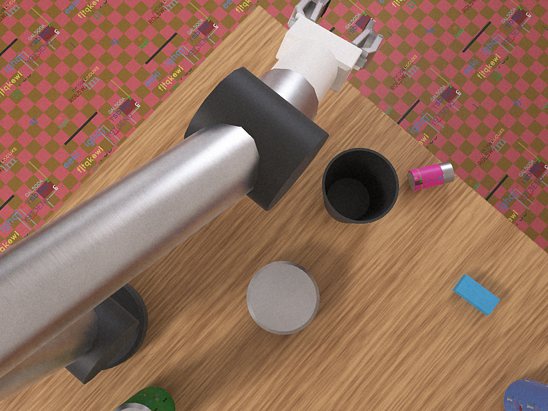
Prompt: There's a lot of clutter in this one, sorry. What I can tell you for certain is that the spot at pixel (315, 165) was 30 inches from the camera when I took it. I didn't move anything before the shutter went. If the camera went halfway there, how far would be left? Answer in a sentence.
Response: That would be 15 inches.

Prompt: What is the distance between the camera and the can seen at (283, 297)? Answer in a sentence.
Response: The camera sees the can seen at (283, 297) at a depth of 28 inches.

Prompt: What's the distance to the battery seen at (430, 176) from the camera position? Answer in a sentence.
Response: Seen from the camera, the battery seen at (430, 176) lies at a depth of 29 inches.

